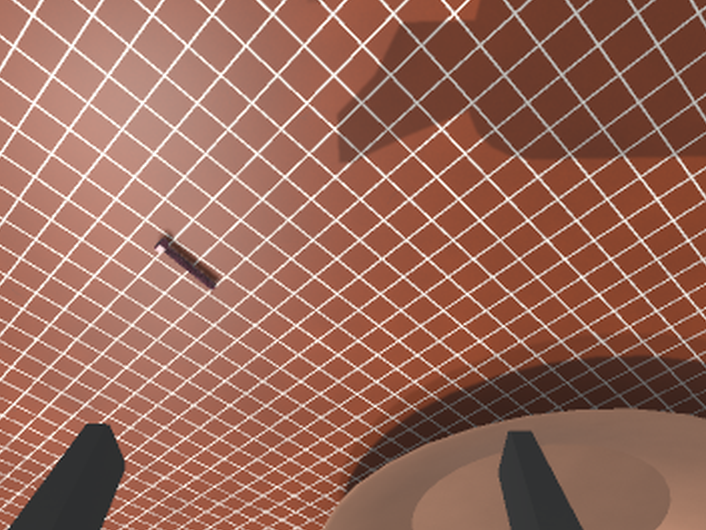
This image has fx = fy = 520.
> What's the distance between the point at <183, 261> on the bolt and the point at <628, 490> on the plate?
around 23.6 centimetres
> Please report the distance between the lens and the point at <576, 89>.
around 14.4 centimetres
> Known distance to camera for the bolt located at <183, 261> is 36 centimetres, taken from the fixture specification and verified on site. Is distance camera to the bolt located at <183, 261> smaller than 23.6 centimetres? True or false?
false
